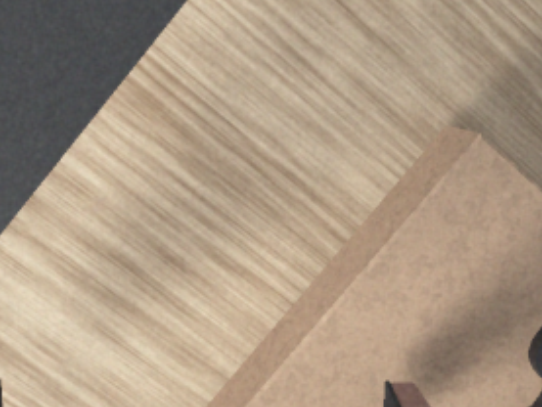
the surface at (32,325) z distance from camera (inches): 6.1
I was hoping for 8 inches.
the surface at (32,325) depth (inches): 6.1
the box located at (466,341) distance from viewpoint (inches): 5.7
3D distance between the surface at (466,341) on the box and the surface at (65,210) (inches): 3.8
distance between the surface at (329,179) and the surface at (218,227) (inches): 1.1
